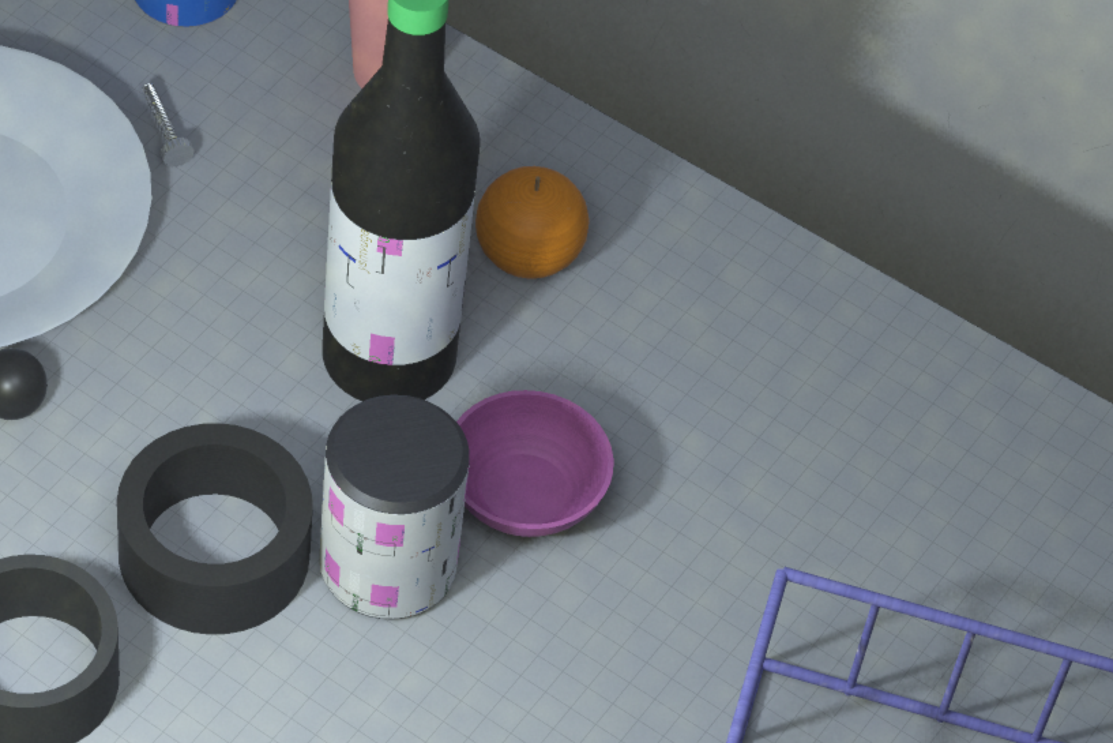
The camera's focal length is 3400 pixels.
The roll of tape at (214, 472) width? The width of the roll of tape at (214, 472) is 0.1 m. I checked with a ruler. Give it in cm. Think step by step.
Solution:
Physical span ≈ 10.0 cm (your figure)
No estimate is needed, so the answer is 10.0 cm.
